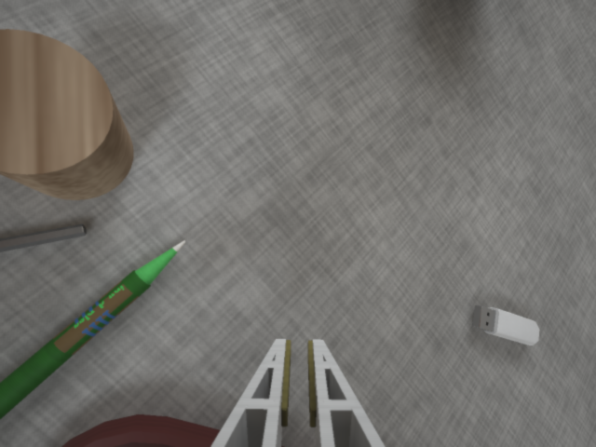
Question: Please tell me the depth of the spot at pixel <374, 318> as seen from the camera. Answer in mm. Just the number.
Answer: 143

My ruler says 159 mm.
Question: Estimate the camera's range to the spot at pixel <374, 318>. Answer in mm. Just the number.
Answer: 159

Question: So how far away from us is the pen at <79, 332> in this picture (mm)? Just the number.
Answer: 103

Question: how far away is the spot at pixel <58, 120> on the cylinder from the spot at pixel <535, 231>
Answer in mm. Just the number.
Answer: 286

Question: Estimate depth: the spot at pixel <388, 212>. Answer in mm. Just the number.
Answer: 170

